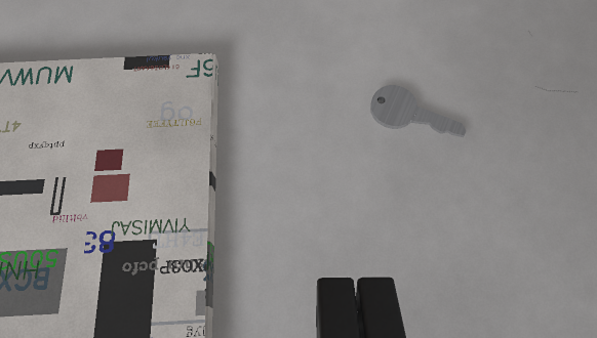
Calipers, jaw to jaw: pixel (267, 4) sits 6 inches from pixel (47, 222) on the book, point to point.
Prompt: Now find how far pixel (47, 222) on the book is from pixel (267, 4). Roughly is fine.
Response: 6 inches

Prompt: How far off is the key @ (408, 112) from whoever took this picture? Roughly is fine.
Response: 10 inches

